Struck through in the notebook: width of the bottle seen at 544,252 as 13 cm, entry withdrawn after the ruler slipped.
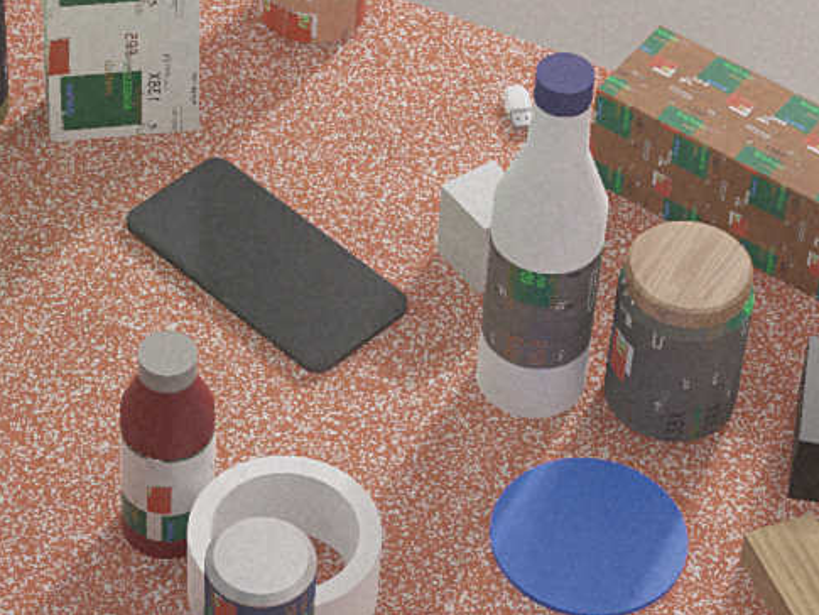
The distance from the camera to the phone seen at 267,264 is 189 cm.
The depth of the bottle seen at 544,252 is 174 cm.
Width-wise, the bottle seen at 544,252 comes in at 6 cm.
